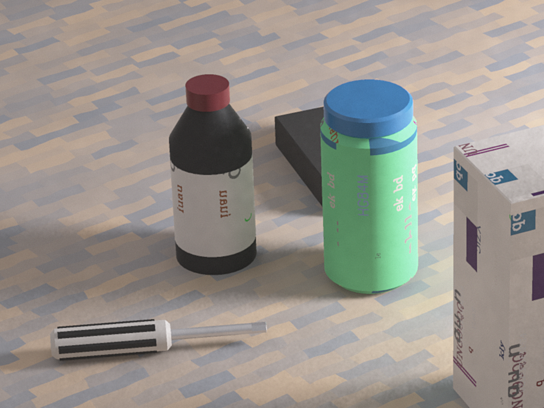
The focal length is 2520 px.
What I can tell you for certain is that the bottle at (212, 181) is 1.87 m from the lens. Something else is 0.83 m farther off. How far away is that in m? 2.7 m
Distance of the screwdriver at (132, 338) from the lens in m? ~1.81 m
